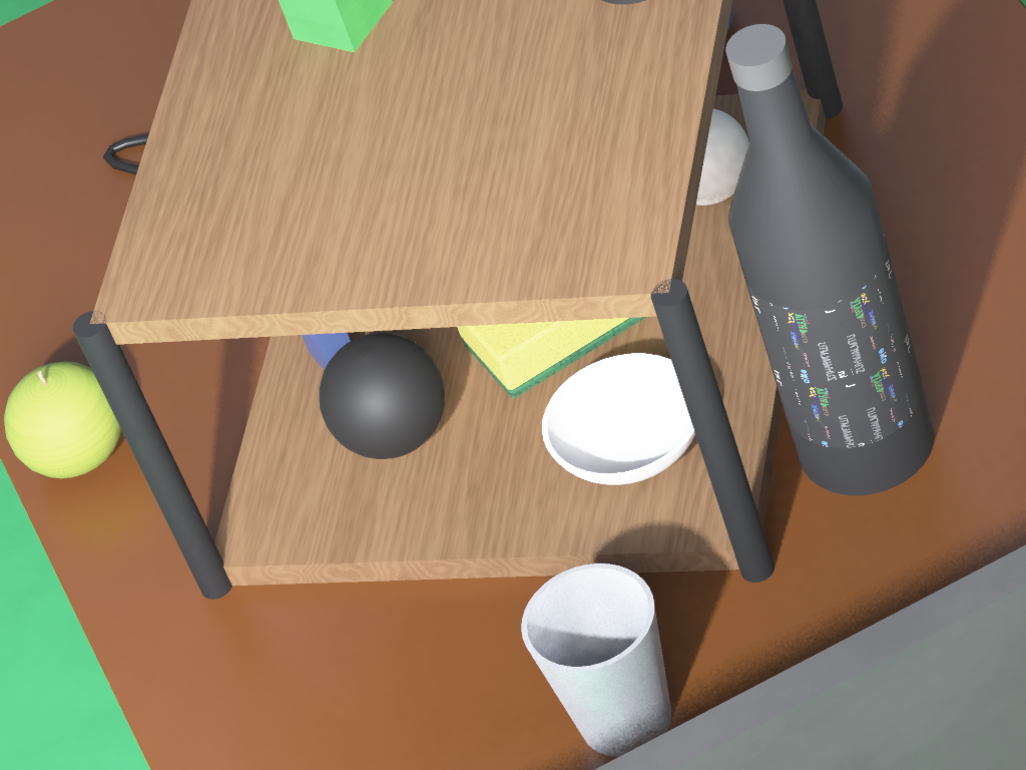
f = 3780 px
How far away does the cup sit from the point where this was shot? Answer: about 1.98 m
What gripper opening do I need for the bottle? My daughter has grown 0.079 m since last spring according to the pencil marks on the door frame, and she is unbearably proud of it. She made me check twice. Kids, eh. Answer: about 0.07 m
